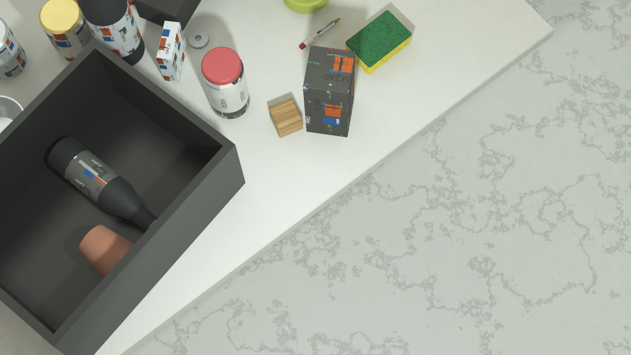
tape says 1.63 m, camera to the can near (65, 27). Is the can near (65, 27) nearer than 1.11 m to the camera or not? no
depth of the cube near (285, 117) 1.63 m
